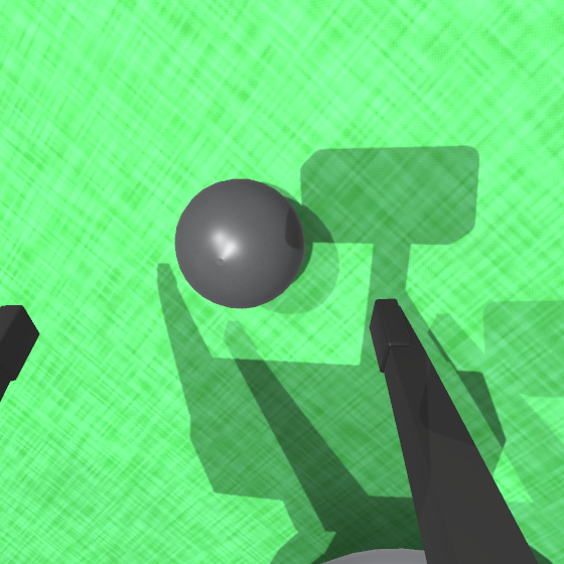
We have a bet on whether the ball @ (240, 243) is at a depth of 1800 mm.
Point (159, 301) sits 200 mm from the camera.
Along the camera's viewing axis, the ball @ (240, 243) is 133 mm out.
